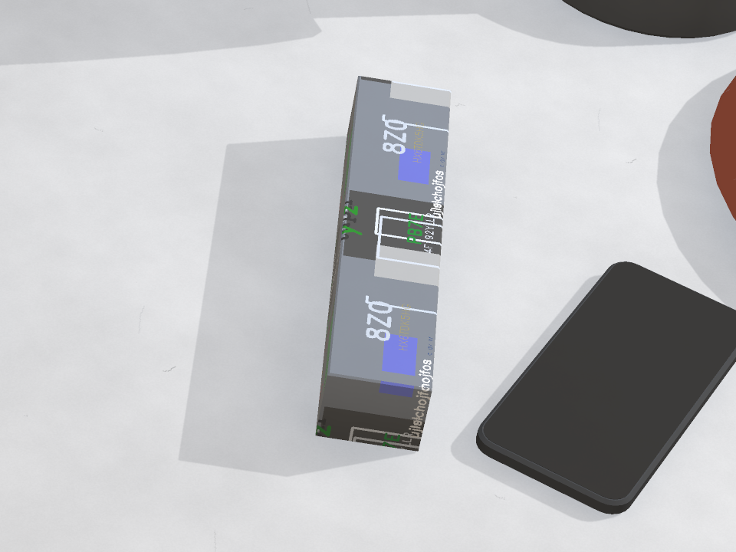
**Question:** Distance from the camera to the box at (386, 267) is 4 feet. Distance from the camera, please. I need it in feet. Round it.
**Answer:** 4 feet

